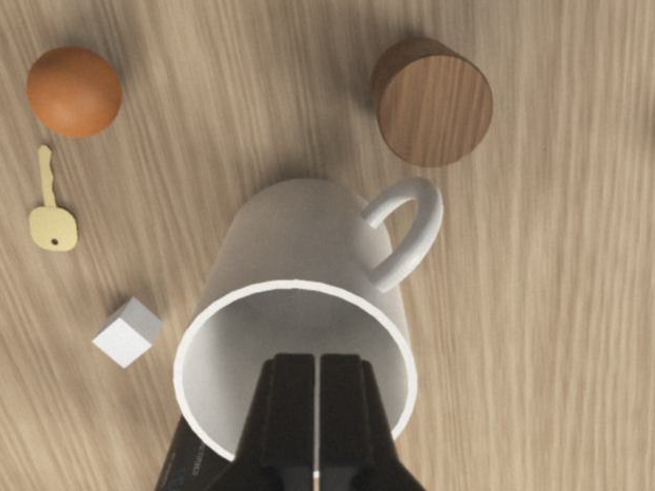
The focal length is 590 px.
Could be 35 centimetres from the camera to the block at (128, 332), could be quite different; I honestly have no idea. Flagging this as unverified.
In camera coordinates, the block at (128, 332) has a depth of 31 centimetres.
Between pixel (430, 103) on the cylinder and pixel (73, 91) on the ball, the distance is 15 centimetres.
